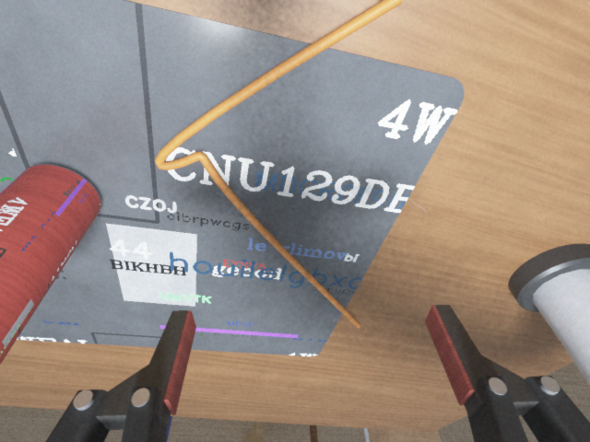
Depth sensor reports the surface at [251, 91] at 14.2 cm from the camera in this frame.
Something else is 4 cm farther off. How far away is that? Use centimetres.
18.2 cm.
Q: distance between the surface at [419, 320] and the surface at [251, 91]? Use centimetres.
25 cm.
